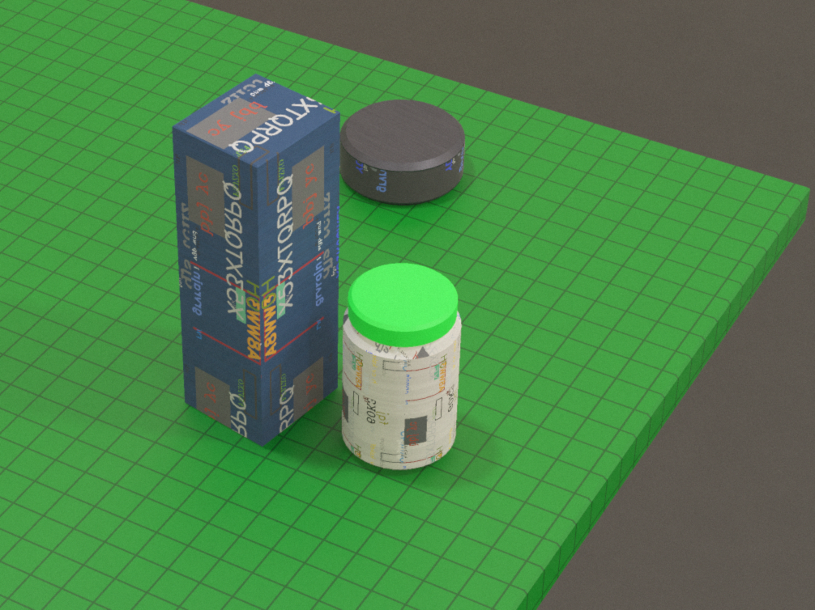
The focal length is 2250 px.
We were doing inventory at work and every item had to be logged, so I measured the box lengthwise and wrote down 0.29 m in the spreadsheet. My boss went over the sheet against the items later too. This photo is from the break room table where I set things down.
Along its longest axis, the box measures 0.29 m.
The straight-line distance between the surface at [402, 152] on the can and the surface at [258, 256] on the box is 0.38 m.
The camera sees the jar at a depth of 1.66 m.
